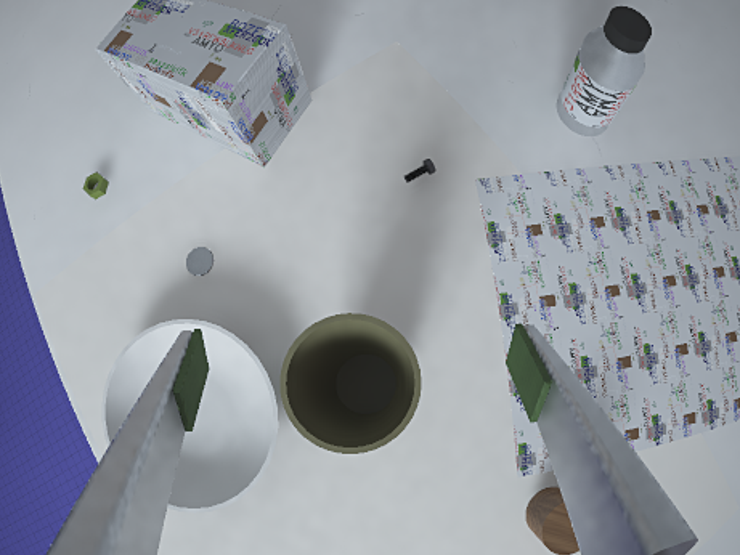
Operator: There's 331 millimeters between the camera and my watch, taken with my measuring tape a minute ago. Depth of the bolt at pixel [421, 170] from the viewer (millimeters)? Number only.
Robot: 337
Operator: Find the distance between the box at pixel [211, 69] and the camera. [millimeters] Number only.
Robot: 270
